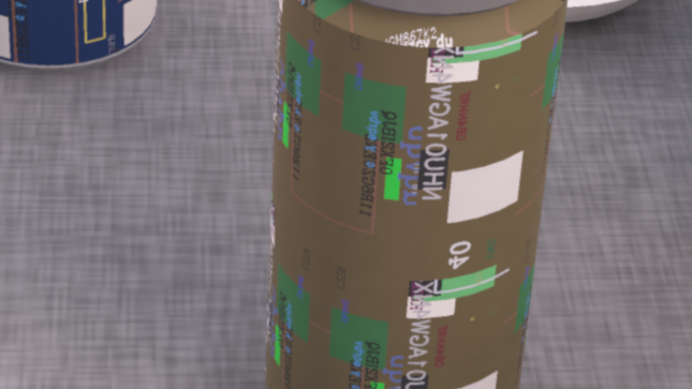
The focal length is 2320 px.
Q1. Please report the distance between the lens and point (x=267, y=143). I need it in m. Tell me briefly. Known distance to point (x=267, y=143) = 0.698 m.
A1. According to the information above, 0.698 m.

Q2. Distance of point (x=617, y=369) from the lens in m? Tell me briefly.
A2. 0.623 m from the camera.

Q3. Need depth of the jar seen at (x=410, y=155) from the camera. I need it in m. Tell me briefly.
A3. It's 0.518 m away.

